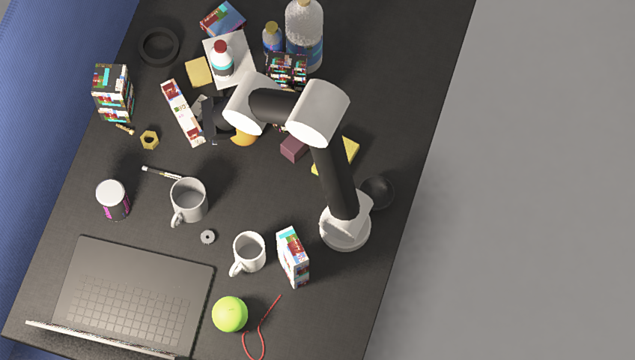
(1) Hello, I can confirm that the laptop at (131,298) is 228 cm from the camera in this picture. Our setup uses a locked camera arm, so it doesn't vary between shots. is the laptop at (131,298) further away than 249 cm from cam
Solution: No
